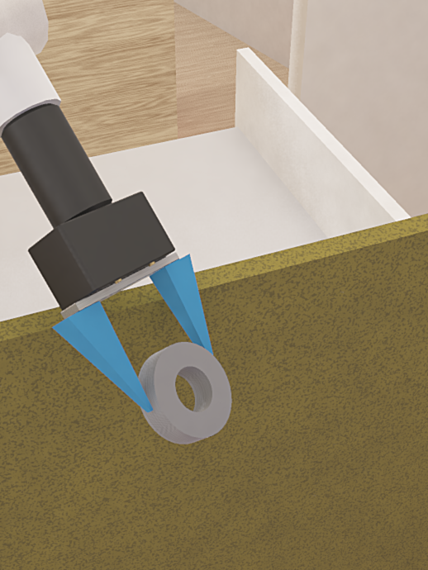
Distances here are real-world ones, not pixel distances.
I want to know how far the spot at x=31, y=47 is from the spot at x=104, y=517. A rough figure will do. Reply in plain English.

Somewhere around 41 cm.

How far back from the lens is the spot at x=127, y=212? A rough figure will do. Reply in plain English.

Its depth is about 58 cm.

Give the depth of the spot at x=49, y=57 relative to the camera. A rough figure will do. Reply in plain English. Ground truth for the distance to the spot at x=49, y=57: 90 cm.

That's given as 90 cm.

